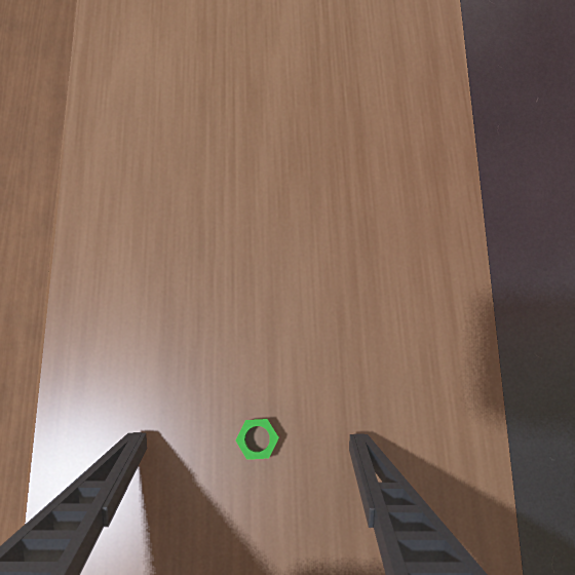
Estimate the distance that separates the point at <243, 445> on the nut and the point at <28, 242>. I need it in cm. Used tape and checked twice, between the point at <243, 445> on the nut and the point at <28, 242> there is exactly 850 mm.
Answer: 85 cm
